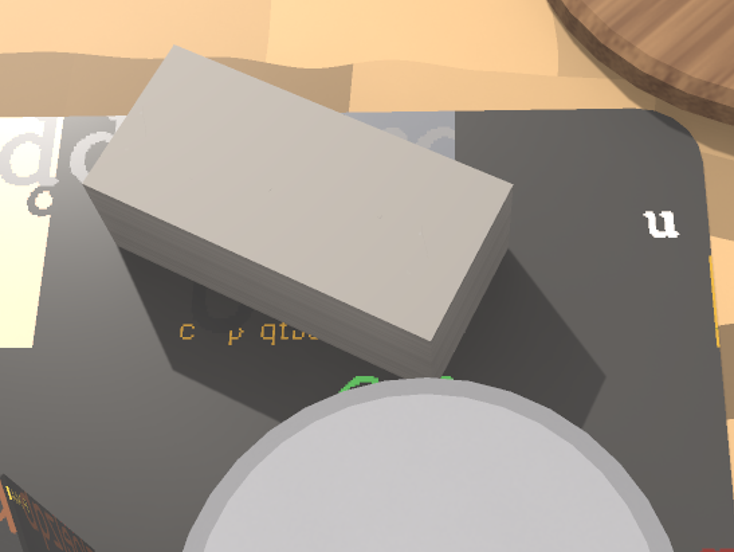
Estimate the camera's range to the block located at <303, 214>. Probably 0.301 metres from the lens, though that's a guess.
0.292 metres

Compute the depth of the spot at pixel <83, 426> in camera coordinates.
0.31 metres

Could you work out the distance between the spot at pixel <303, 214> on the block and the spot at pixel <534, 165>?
0.07 metres

